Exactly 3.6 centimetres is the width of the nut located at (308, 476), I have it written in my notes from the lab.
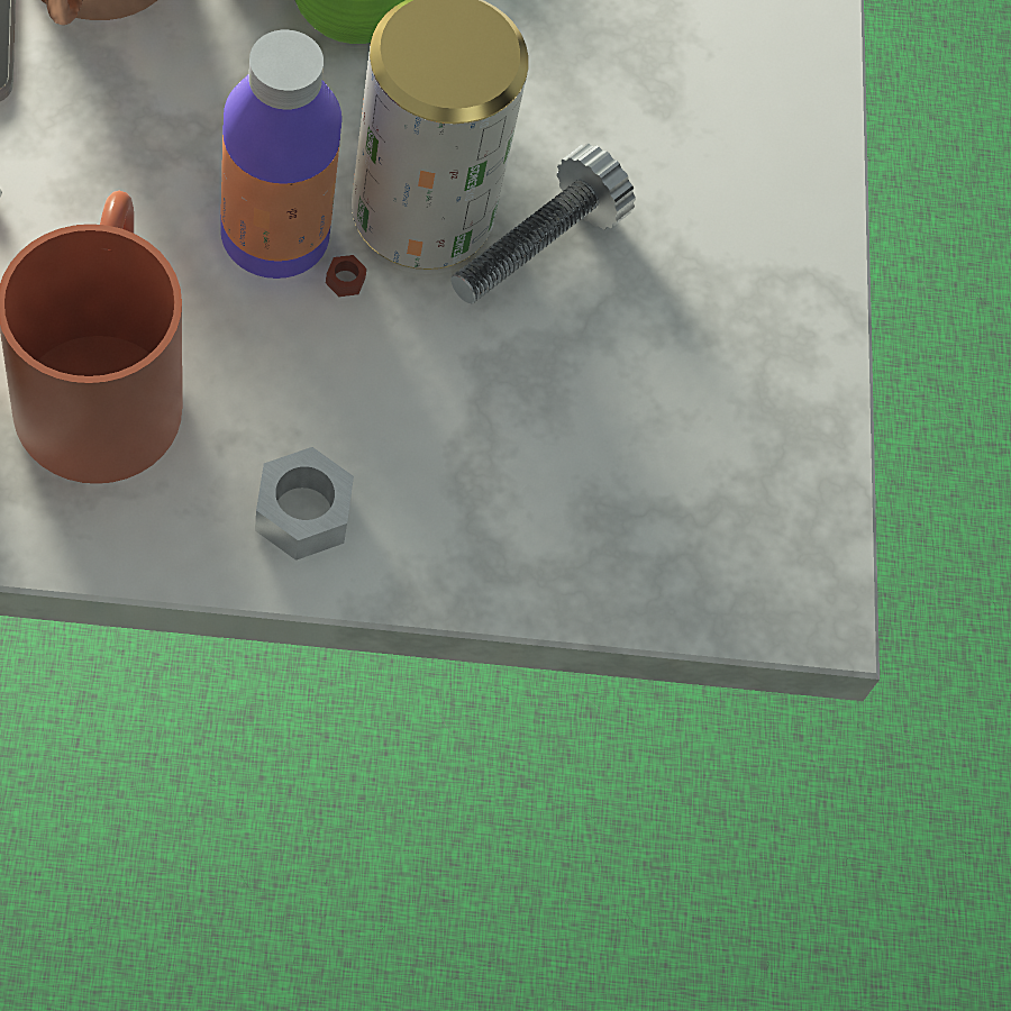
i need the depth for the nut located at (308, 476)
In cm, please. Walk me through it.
Physical size ~ 3.6 cm (from the question)
Edge pixels: (259, 497), (349, 510)
Size in pixels = sqrt((349 - 259)**2 + (510 - 497)**2) = 91 px
Focal length ~ 2260 px
Depth = focal length * physical size / size in pixels = 2260 * 3.6 / 91 = 89.4 cm
